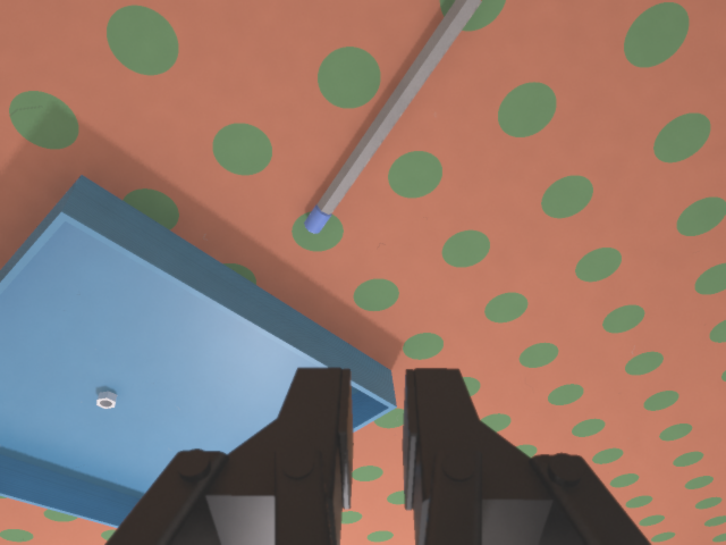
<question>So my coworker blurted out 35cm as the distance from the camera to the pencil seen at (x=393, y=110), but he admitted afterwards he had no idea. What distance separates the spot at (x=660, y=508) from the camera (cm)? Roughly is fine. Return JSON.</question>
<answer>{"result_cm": 51}</answer>
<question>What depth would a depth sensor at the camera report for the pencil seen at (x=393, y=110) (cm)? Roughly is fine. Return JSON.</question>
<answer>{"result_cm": 21}</answer>
